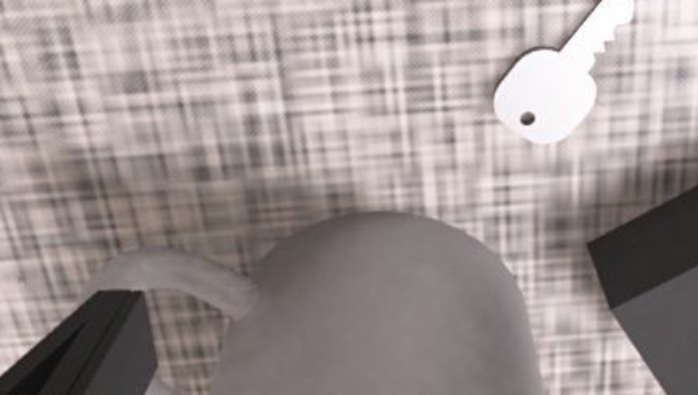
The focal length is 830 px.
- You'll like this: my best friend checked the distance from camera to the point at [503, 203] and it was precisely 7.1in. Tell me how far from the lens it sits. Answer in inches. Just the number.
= 7.1
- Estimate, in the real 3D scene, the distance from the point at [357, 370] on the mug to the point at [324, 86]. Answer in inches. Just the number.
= 2.3
